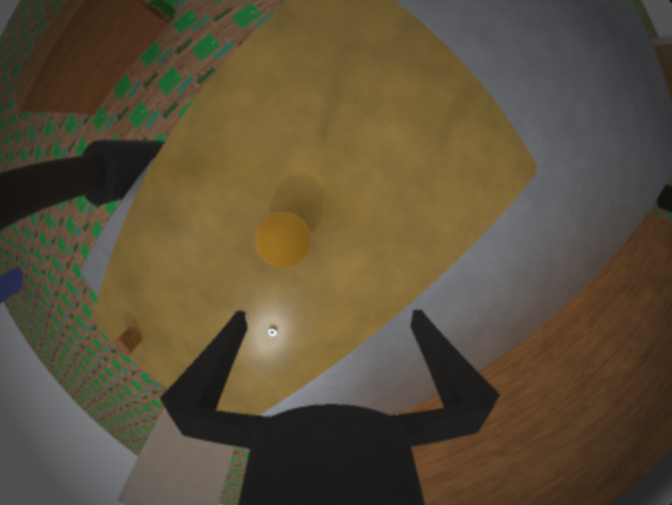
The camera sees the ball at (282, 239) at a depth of 23 centimetres.
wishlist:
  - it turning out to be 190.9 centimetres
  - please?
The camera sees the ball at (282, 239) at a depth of 23 centimetres.
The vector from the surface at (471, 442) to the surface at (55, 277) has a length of 286.3 centimetres.
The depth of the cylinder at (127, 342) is 30.5 centimetres.
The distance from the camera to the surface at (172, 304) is 31.6 centimetres.
